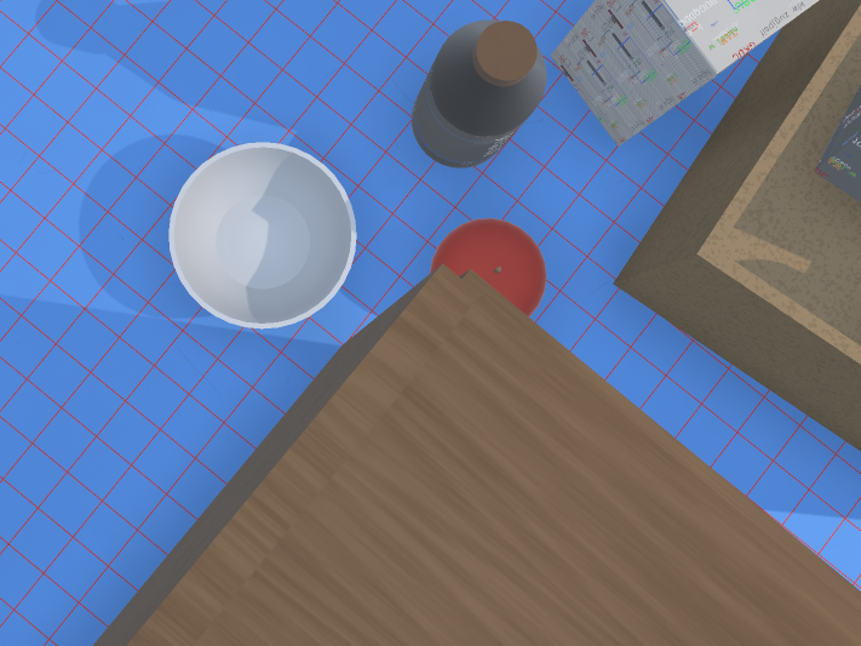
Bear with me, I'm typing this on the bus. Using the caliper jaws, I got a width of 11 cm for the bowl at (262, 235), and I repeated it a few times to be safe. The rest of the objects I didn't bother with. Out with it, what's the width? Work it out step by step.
Real span ~ 11.0 cm (given)
No estimate is needed, so the answer is 11.0 cm.
